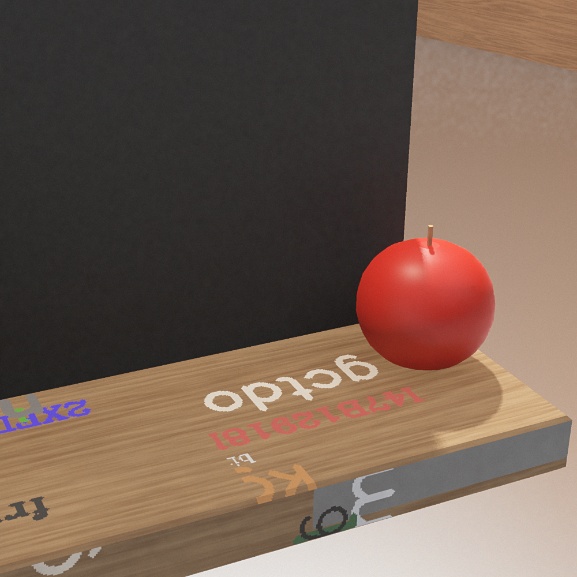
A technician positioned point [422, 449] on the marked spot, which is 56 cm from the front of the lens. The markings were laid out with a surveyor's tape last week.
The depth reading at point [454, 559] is 157 cm.
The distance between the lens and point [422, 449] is 56 cm.
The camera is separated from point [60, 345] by 60 cm.
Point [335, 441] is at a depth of 57 cm.
